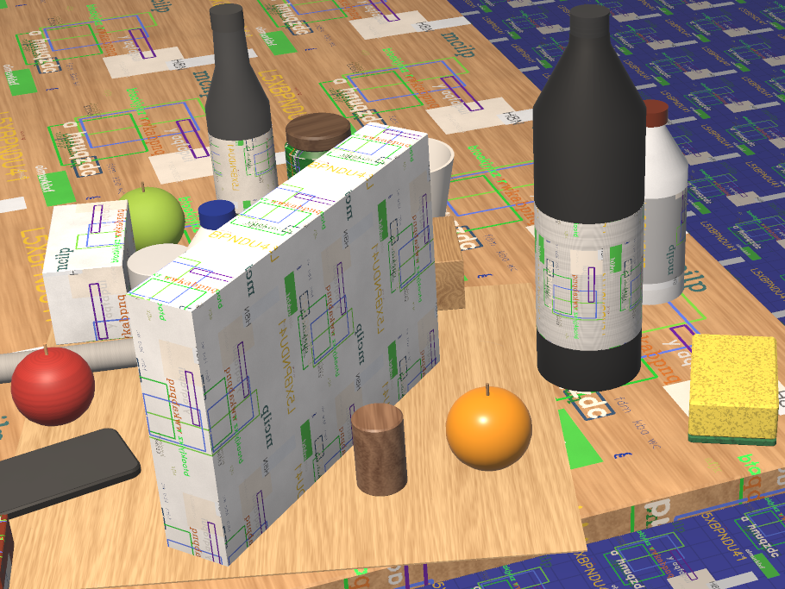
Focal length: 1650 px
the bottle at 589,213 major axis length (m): 0.3
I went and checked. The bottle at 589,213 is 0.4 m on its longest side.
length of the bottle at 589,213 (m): 0.4
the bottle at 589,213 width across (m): 0.1
